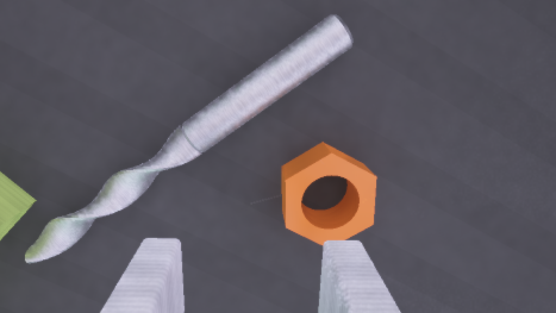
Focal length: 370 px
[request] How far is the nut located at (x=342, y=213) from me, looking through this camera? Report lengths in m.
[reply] 0.115
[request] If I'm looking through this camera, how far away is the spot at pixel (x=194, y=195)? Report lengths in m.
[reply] 0.117
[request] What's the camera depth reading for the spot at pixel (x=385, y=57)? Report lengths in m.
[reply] 0.11
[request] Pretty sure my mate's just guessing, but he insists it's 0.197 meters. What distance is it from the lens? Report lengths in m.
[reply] 0.11
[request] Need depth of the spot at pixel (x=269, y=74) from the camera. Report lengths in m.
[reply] 0.099
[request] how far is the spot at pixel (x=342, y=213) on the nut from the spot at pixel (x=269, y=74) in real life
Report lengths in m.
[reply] 0.048
